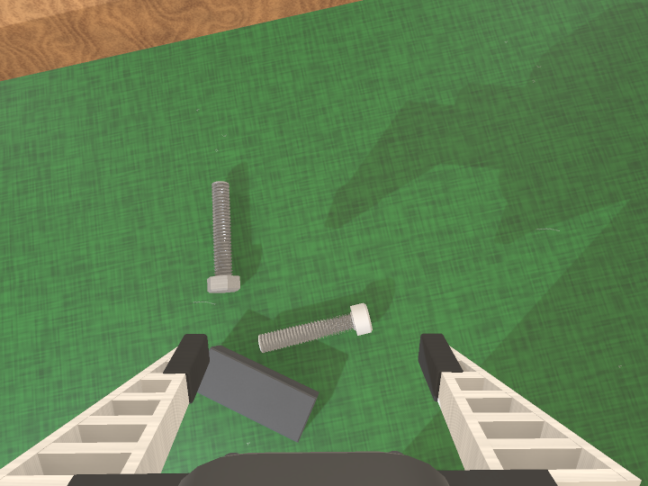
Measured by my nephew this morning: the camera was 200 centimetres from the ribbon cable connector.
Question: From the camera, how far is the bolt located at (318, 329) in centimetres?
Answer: approximately 19.8 centimetres

